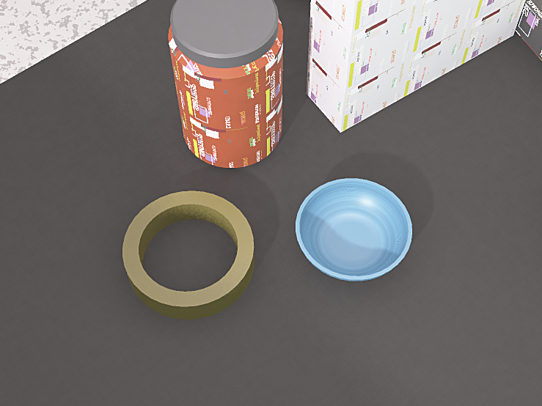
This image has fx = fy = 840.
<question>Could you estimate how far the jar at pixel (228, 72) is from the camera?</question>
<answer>605 mm.</answer>
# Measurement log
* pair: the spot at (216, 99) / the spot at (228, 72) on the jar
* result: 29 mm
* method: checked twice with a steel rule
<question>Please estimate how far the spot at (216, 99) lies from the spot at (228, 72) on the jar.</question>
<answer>29 mm.</answer>
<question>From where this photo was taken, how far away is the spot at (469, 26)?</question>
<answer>714 mm.</answer>
